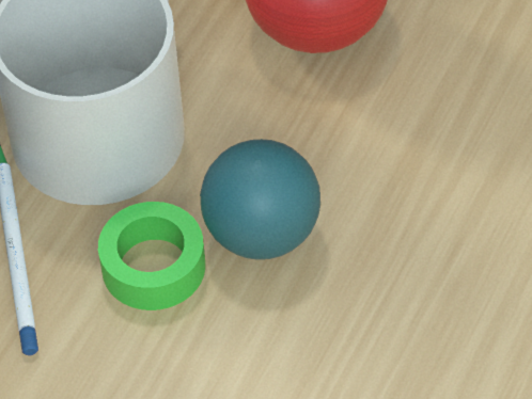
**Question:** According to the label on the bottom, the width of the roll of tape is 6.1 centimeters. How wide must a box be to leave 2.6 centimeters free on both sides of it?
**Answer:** 11.3 centimeters.

